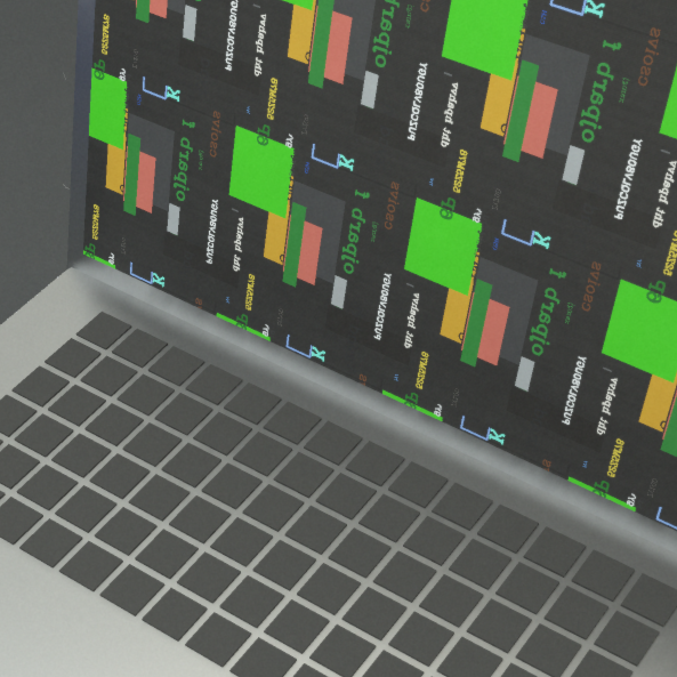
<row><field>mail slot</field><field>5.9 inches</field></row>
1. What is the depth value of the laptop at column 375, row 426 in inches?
23
